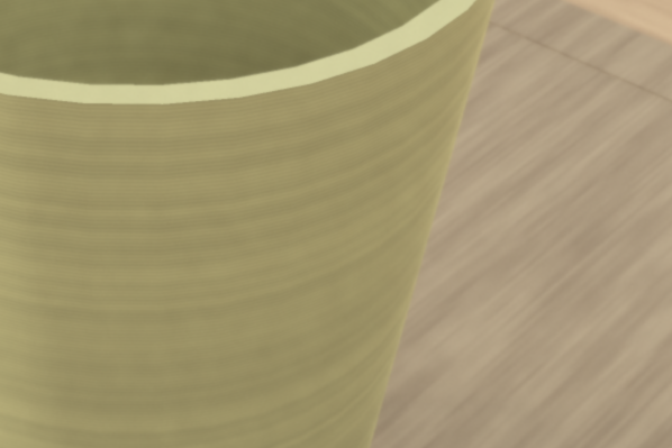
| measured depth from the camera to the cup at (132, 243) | 18 cm |
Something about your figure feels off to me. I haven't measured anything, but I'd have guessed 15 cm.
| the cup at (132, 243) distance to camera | 18 cm |
